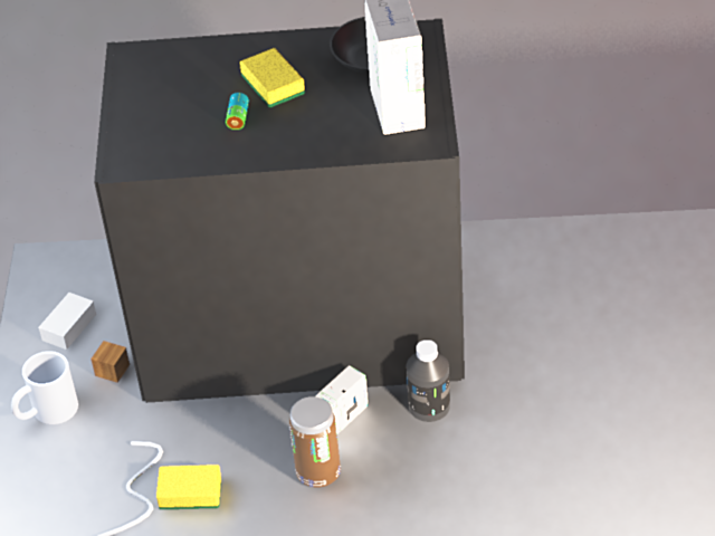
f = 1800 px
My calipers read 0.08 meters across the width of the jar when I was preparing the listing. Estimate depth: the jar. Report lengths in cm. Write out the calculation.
Physical size ≈ 8.0 cm (your figure)
Edge pixels: (292, 444), (337, 439)
Apparent size = √((337 − 292)² + (444 − 439)²) = 45 px
Distance from the camera = focal length × physical size ÷ apparent size = 1800 × 8.0 ÷ 45 = 320.0 cm
